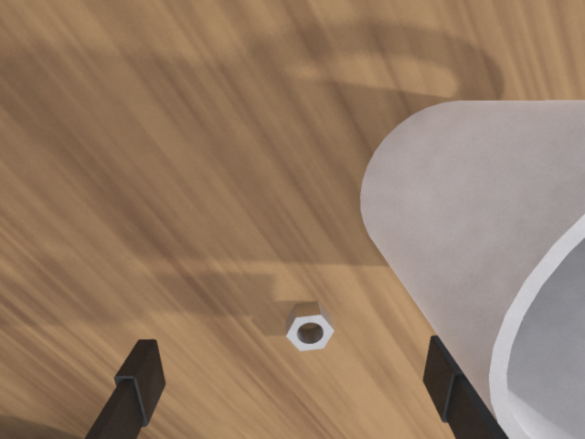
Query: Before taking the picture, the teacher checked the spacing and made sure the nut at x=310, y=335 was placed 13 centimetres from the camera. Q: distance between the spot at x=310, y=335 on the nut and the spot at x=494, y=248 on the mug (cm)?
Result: ~9.7 centimetres
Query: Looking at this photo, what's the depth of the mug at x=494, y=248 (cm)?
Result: ~4.6 centimetres
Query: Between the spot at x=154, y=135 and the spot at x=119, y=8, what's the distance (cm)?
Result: ~3.6 centimetres
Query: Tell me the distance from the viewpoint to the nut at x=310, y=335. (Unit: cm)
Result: 13 centimetres
